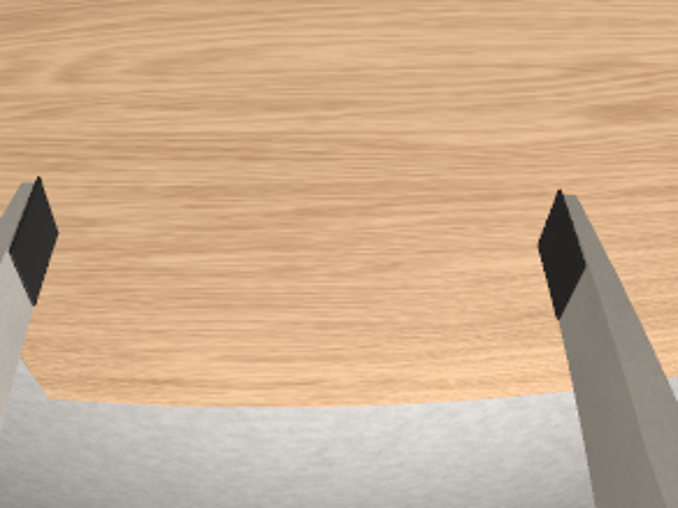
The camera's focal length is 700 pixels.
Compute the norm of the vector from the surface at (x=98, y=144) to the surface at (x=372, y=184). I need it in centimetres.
Around 19.3 cm.
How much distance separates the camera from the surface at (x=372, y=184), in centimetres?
Around 49.1 cm.
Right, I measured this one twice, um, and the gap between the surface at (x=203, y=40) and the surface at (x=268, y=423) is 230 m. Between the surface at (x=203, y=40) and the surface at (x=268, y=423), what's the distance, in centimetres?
230 m can't be right. It looks like about 226.4 cm.
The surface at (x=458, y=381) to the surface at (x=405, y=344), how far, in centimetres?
Around 10.1 cm.
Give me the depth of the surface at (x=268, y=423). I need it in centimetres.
Around 252.2 cm.
